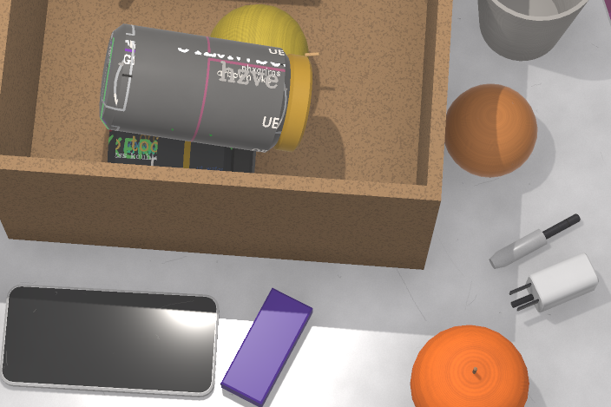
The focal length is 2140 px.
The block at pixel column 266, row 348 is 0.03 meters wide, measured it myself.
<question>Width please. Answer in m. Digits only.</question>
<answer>0.03</answer>
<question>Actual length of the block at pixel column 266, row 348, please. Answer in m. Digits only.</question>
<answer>0.07</answer>
